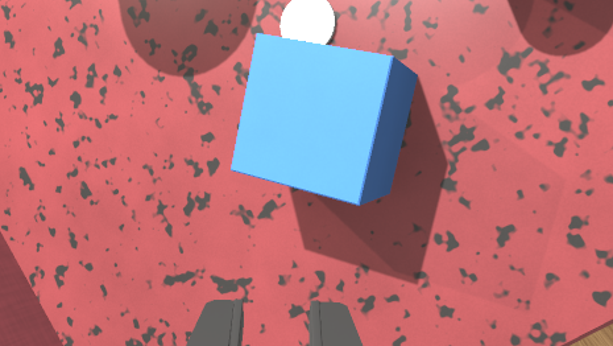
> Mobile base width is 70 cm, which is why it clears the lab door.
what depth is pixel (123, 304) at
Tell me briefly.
The camera is 26.4 cm from pixel (123, 304).
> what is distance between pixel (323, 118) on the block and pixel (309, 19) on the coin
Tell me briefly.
Straight line: 6.6 cm.
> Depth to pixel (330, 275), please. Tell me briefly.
The camera is 22.4 cm from pixel (330, 275).
